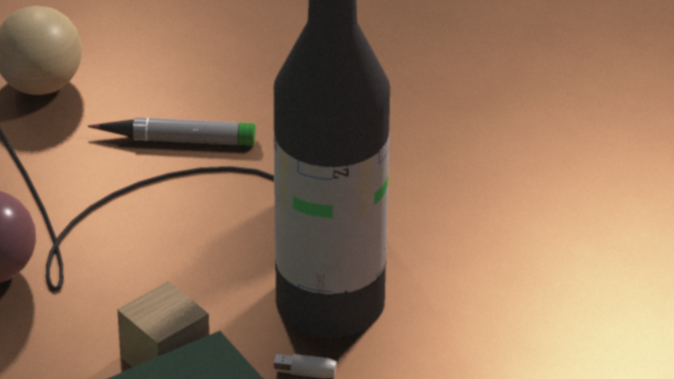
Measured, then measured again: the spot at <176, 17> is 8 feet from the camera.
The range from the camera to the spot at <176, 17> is 8 feet.
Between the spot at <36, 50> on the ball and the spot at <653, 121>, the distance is 2 feet.
